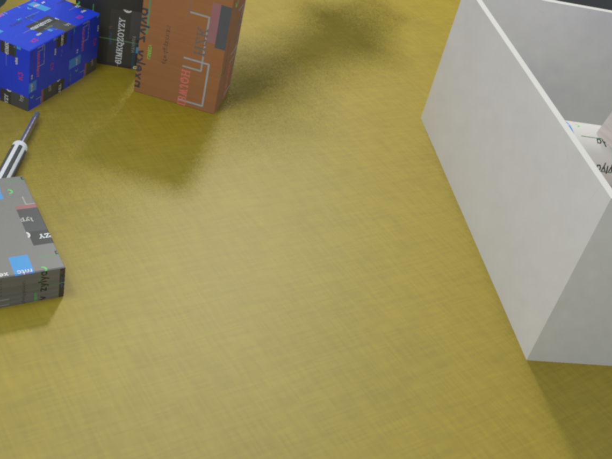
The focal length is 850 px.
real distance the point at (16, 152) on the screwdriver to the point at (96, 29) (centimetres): 20.9
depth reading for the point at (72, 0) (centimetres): 107.9
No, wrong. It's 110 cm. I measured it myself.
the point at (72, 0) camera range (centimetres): 110
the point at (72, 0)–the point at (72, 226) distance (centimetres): 47.1
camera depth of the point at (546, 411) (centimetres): 68.6
